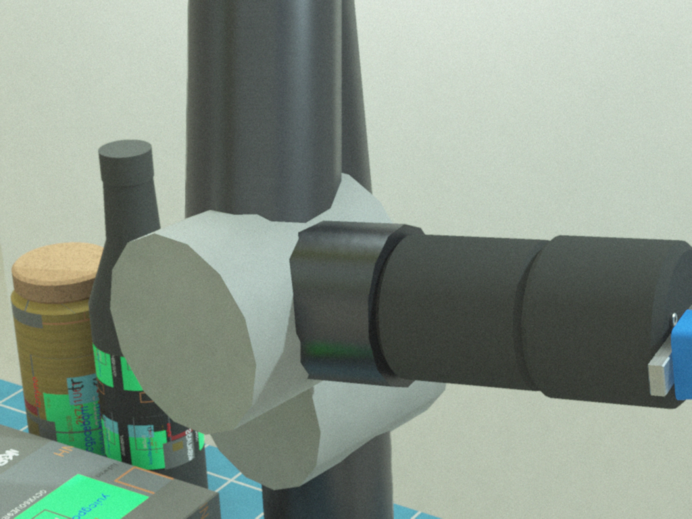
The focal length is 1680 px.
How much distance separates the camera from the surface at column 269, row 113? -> 70.7 centimeters.
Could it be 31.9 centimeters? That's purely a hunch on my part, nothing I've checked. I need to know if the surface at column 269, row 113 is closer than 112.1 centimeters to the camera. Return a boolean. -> True
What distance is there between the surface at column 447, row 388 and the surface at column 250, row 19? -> 58.2 centimeters.
